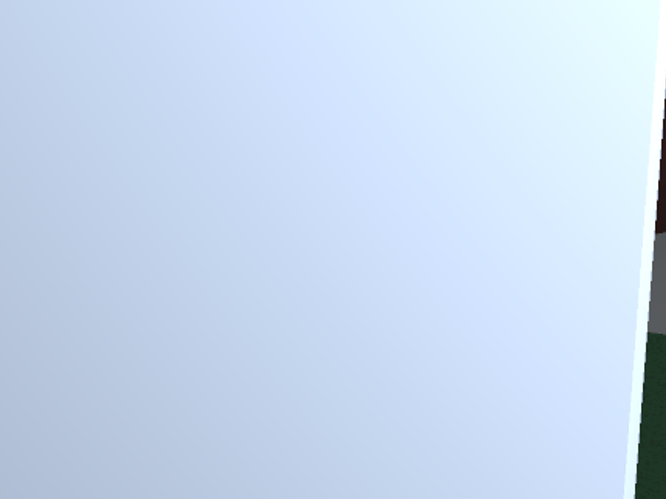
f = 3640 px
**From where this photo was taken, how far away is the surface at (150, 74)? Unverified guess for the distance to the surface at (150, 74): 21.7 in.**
About 15.6 in

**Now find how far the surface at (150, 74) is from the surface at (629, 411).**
About 2.5 in

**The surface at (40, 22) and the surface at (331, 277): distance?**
About 1.7 in

